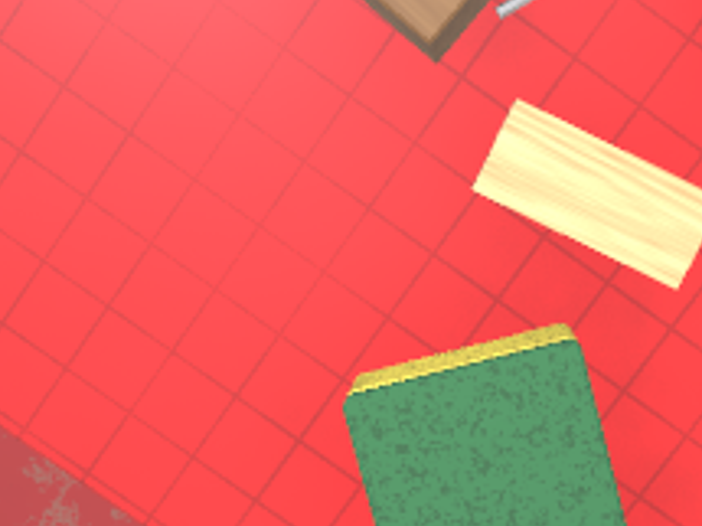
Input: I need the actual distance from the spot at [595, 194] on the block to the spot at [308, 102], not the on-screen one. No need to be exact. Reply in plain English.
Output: Roughly 9 centimetres.
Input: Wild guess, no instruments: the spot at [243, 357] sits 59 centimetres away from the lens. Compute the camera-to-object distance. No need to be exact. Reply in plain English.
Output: About 30 centimetres.
